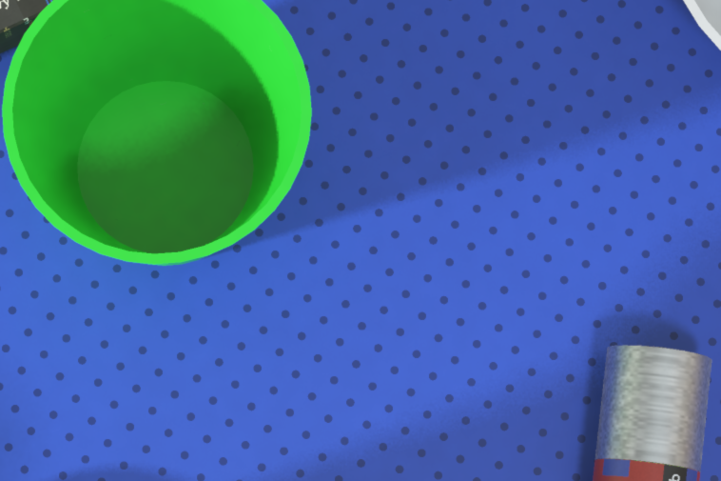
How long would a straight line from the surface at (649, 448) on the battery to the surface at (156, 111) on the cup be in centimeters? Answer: Somewhere around 19 cm.
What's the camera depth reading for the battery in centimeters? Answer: 87 cm from the camera.
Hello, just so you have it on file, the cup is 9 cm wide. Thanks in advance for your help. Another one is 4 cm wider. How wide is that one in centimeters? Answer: Going by the figure you gave, it's 13 cm.
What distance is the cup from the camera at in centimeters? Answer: Depth: 92 cm.
